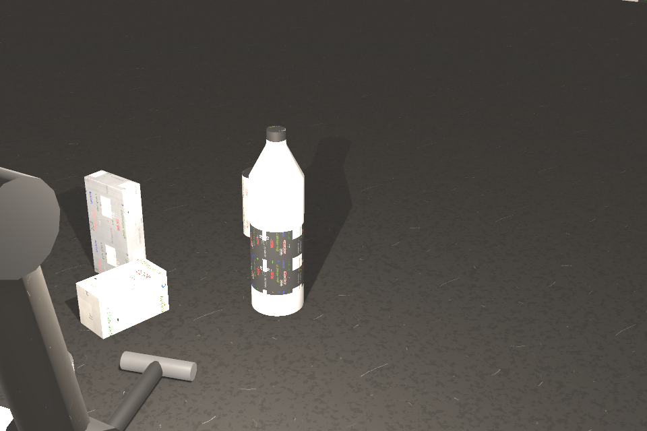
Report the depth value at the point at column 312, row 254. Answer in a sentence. The camera depth at the point at column 312, row 254 is 1.61 m.
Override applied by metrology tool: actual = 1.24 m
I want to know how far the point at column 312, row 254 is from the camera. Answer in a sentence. The point at column 312, row 254 has a depth from the camera of 1.24 m.
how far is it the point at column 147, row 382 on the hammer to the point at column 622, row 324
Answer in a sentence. Measured point to point, the point at column 147, row 382 on the hammer and the point at column 622, row 324 are 0.59 m apart.
